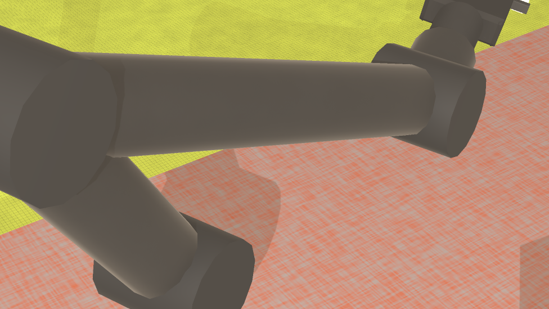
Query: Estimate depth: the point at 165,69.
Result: 567 millimetres
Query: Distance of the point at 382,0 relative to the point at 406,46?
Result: 283 millimetres
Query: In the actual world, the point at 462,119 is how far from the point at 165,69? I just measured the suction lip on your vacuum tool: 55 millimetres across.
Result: 330 millimetres
